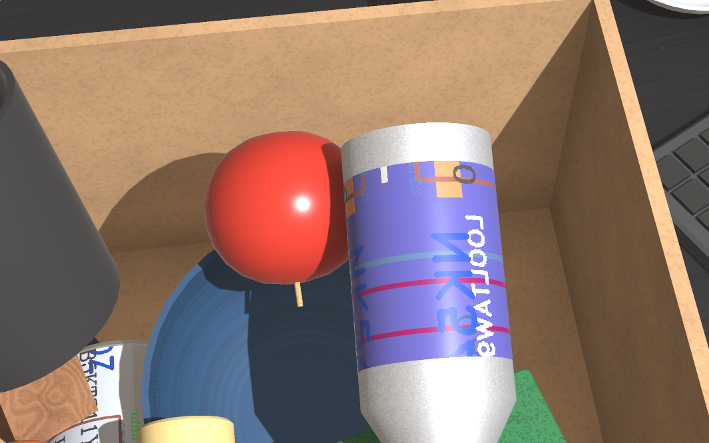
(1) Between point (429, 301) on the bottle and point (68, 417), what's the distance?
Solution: ~6.8 inches.
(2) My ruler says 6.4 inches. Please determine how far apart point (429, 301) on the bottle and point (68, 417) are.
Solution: 6.4 inches.
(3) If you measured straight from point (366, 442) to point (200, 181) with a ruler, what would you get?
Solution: ~6.9 inches.
